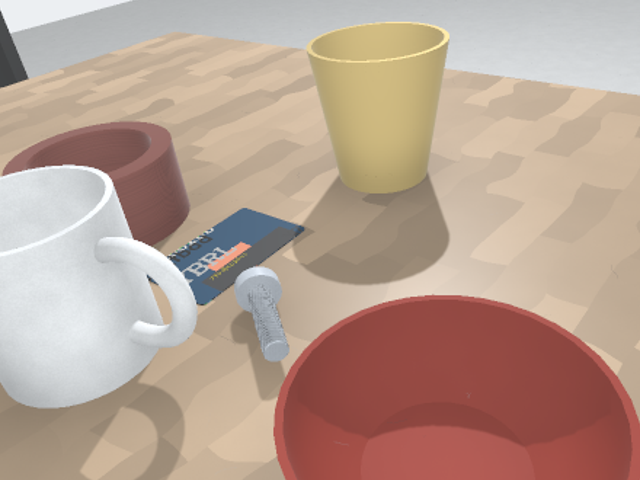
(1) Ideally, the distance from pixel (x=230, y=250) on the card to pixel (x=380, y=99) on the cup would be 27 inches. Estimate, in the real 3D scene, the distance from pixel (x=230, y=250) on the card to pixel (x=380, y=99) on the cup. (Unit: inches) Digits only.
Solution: 4.9
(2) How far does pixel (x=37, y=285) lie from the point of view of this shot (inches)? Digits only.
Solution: 8.5
